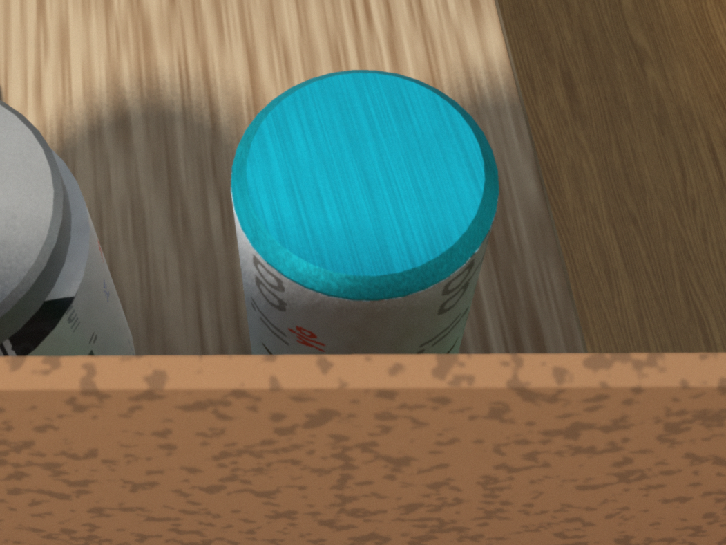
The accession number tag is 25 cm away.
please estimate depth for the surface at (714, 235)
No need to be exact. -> About 123 cm
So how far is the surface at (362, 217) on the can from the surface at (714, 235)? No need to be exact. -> About 102 cm
